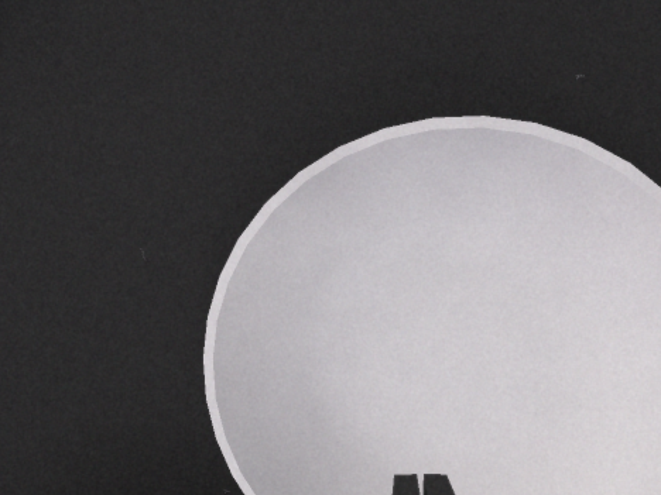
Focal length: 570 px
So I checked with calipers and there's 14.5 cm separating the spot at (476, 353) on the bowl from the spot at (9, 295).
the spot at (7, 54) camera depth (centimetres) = 16.6
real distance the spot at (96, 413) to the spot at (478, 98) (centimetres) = 15.1
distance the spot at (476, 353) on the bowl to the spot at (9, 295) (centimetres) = 14.5
